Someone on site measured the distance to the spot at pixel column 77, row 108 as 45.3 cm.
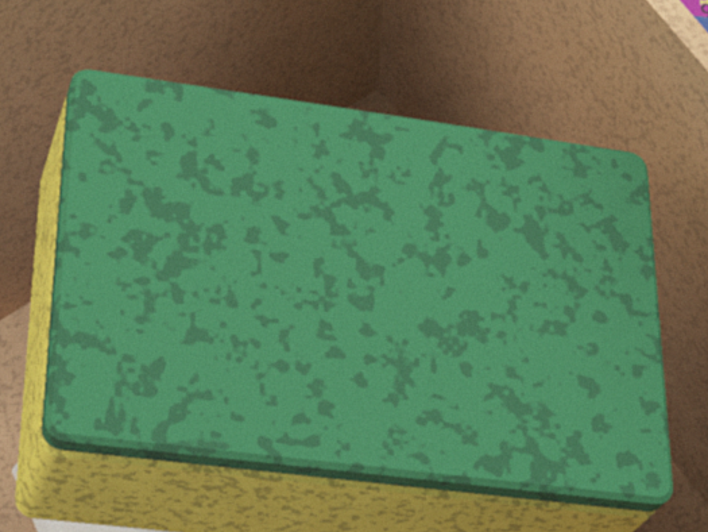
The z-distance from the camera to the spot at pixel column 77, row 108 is 45.3 cm.
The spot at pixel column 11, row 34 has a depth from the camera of 53.4 cm.
